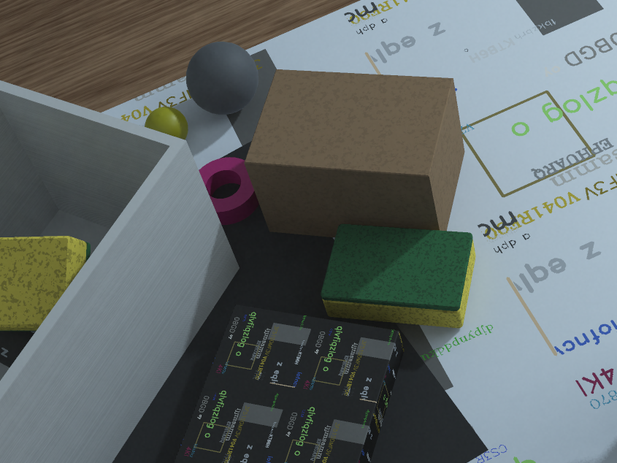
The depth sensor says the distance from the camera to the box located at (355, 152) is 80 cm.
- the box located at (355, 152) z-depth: 80 cm
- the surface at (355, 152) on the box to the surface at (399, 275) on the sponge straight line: 8 cm
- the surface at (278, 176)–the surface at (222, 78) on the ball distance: 12 cm
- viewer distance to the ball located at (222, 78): 90.3 cm
